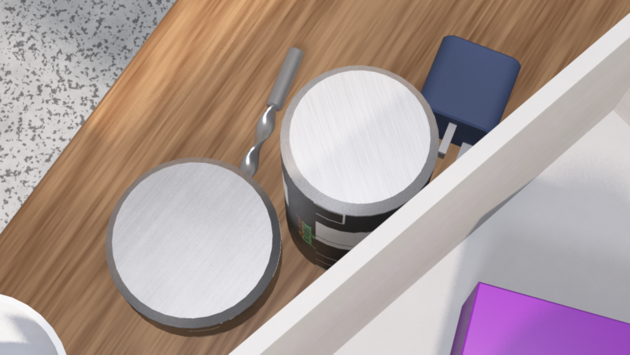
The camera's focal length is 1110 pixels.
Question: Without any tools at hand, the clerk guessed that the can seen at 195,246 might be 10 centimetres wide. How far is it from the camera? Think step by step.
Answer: Actual size ≈ 8.4 cm
Opposite edges: (106, 258), (280, 236)
Size in pixels = √((280 - 106)² + (258 - 236)²) = 175 px
Depth = focal length × actual size / size in pixels = 1110 × 8.4 / 175 = 53.3 cm
